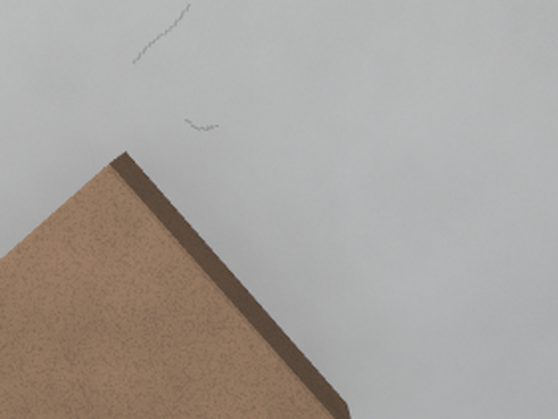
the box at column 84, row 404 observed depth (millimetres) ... 216
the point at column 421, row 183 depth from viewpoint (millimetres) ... 237
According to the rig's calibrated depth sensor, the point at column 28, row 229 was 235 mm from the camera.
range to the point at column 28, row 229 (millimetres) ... 235
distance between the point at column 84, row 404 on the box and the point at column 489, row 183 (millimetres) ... 124
